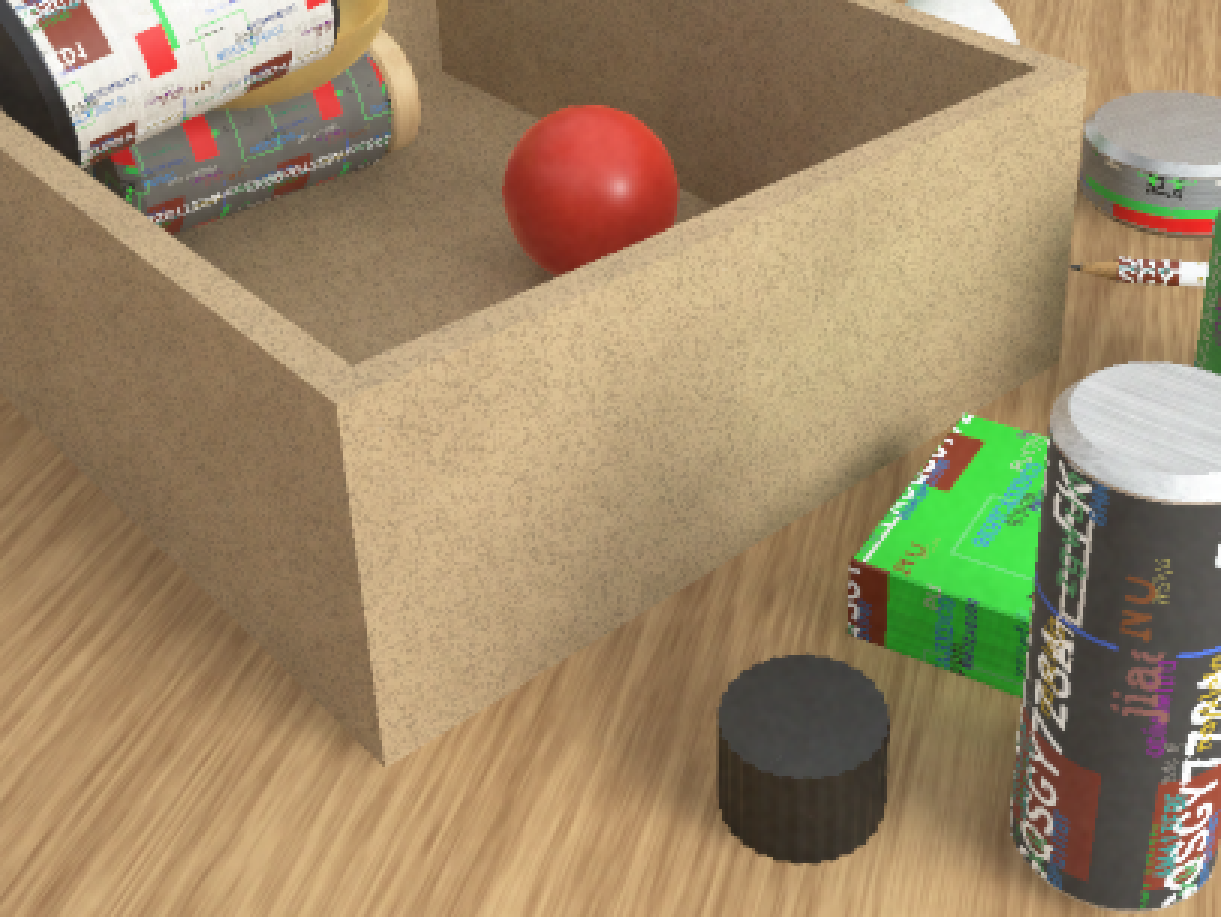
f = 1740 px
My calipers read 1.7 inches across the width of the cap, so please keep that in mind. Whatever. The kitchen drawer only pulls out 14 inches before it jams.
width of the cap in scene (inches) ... 1.7
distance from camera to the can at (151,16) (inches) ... 23.6
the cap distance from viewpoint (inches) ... 17.7
